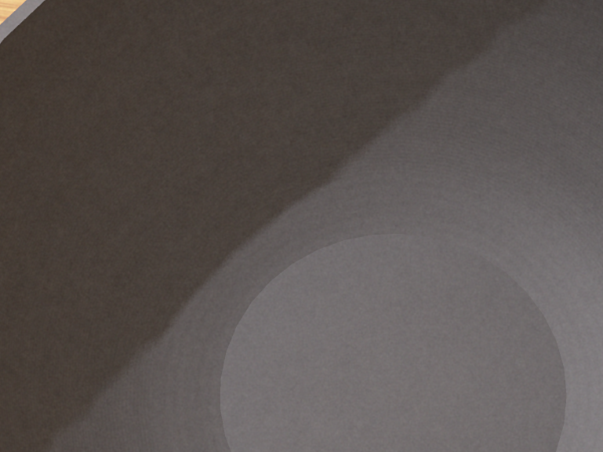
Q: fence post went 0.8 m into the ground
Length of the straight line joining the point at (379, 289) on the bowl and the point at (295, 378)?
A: 0.028 m
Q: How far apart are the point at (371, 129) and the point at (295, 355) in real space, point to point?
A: 0.056 m
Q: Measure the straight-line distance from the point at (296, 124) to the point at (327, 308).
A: 0.043 m
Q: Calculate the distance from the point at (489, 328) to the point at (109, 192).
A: 0.089 m
